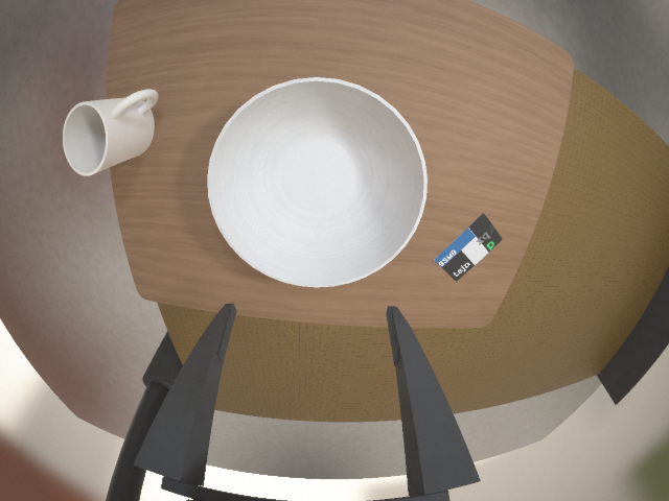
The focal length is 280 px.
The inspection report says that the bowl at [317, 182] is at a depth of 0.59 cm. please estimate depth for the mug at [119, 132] 18.3 cm
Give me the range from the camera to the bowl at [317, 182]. I think there's been a mix-up: it looks like 27.6 cm, not 0.59 cm.
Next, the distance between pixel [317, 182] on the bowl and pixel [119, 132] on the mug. 20.6 cm
